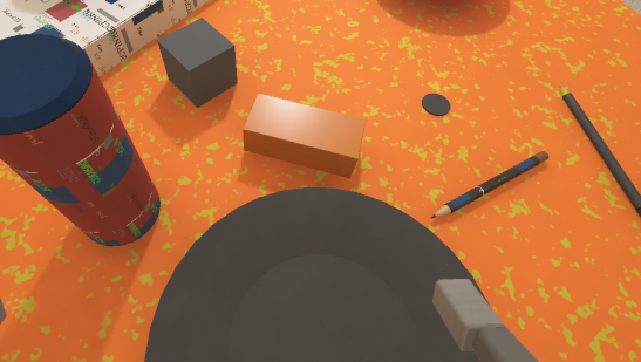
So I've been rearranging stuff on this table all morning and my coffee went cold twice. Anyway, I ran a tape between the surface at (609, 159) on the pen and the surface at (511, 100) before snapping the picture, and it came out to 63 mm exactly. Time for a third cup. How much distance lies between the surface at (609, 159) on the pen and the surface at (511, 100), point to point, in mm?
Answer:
No need to estimate: it's 63 mm.
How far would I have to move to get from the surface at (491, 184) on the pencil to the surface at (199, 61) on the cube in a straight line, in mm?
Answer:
Straight line: 177 mm.
